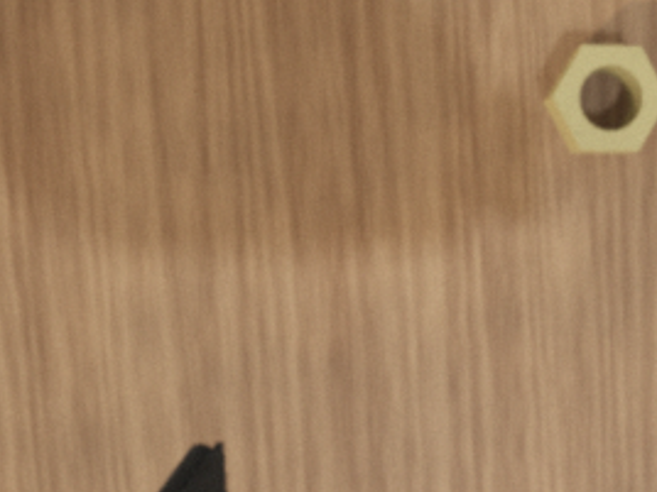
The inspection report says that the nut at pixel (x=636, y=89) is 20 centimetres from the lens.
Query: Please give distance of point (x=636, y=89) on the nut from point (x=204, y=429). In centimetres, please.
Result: 12.1cm.
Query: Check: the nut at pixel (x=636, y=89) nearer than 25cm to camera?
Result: Yes.
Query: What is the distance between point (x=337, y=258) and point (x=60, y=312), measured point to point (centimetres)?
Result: 6cm.
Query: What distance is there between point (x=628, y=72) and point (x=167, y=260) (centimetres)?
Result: 10.7cm.
